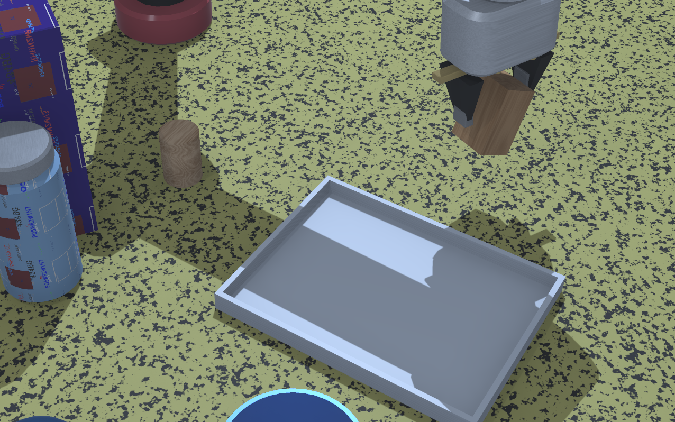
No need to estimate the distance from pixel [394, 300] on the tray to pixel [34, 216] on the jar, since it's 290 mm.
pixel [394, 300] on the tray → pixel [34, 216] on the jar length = 290 mm
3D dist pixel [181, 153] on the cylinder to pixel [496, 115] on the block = 279 mm
